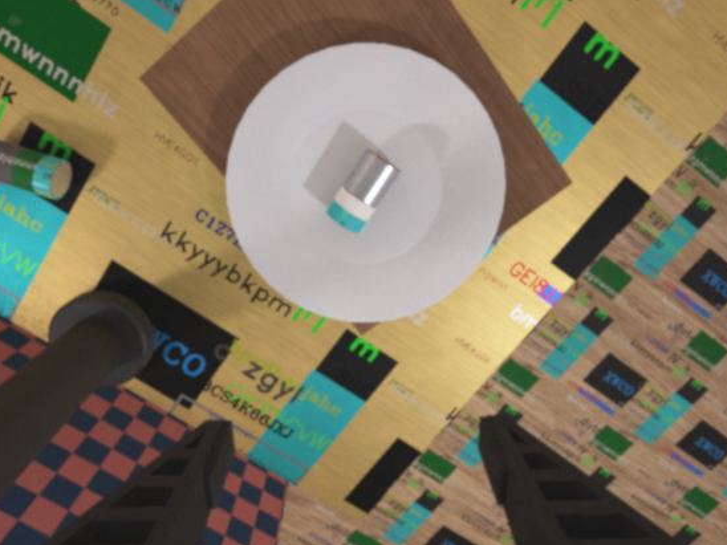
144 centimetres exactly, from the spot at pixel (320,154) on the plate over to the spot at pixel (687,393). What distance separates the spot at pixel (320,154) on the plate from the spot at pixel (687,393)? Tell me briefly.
144 centimetres

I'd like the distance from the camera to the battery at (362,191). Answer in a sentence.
It's 39 centimetres away.

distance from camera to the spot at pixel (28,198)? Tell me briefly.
43 centimetres from the camera.

